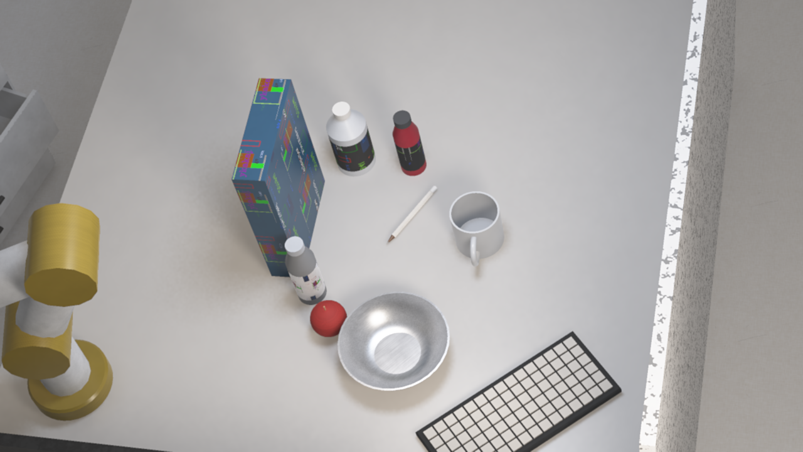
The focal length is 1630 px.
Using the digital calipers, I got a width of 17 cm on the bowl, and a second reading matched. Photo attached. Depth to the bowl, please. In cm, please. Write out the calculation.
True span = 17.0 cm (from the question)
Opposite edges: (343, 366), (443, 316)
Apparent span = sqrt((443 - 343)**2 + (366 - 316)**2) = 112 px
Distance = focal length * true span / apparent span = 1630 * 17.0 / 112 = 247.4 cm
